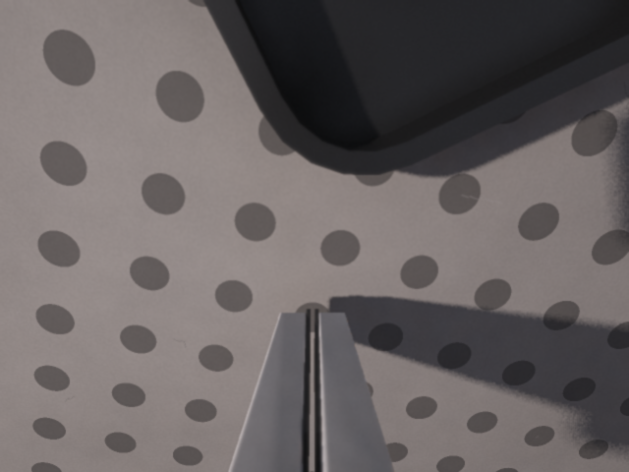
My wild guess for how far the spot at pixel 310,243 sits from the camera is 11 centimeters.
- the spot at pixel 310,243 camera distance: 9 centimeters
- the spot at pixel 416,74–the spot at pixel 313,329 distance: 7 centimeters
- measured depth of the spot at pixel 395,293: 10 centimeters
